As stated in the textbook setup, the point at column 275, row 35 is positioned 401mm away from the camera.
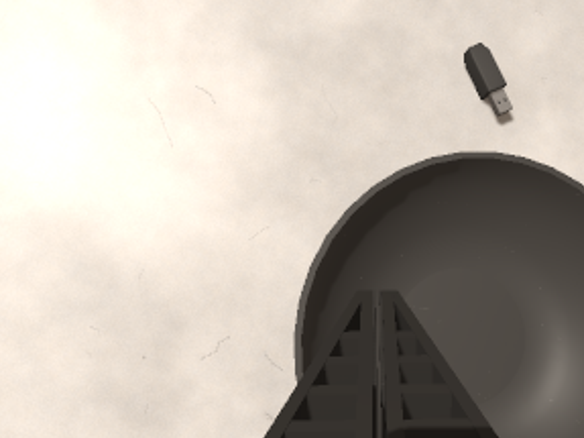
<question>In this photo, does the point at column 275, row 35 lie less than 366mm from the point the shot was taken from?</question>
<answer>no</answer>
